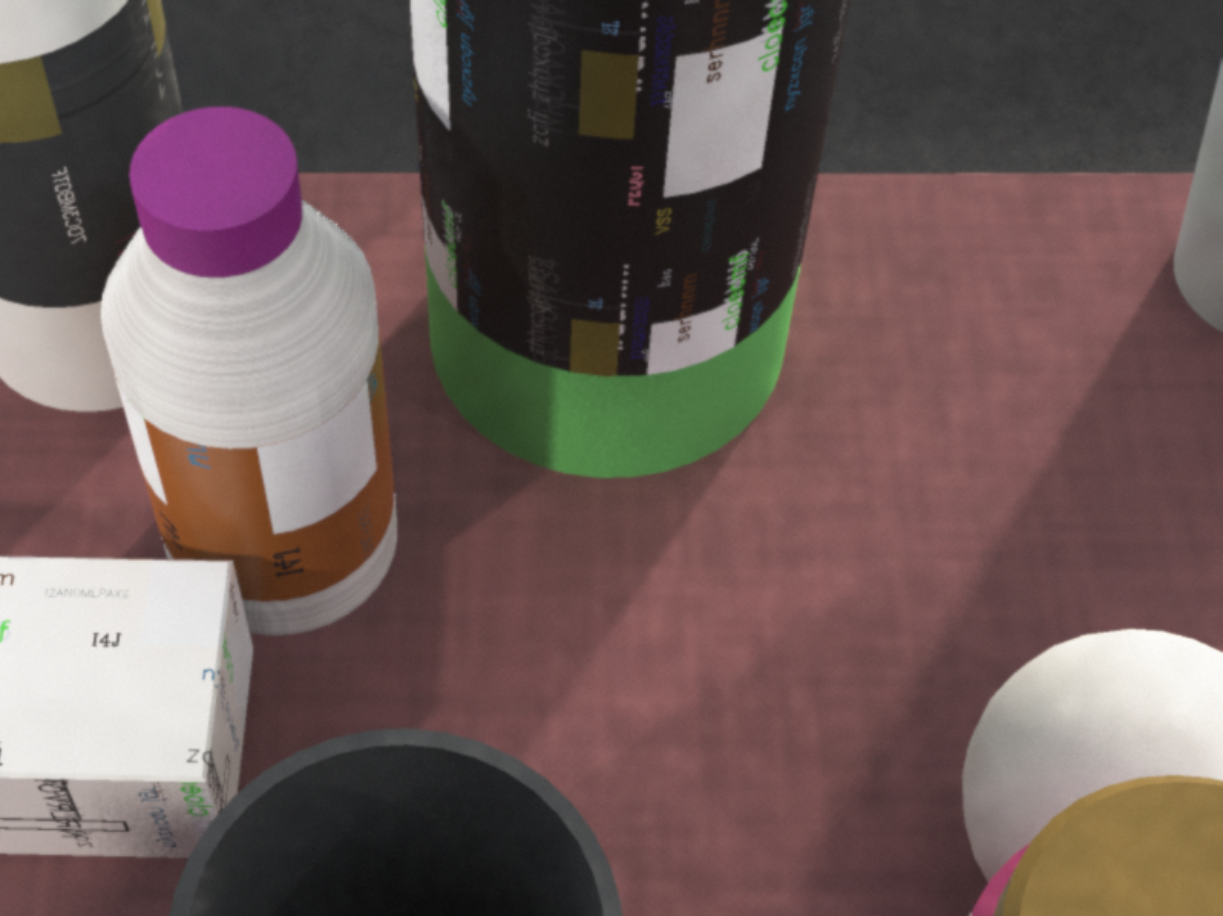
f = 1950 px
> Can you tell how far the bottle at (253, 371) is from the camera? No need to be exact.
0.36 metres
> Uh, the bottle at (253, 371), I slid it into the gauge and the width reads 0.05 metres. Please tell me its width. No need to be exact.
0.05 metres
